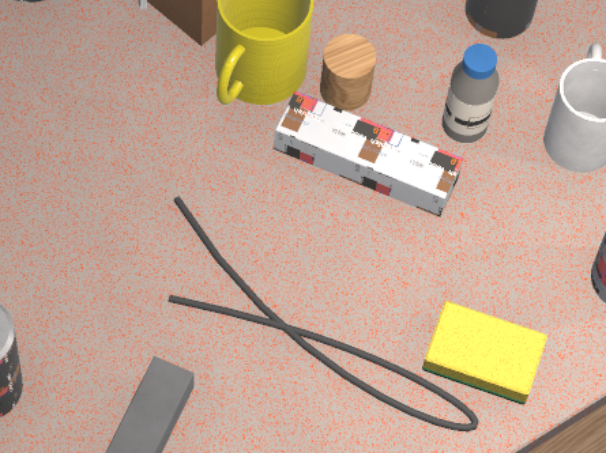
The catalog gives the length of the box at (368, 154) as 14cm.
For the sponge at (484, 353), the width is 5cm.
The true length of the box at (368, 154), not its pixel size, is 14cm.
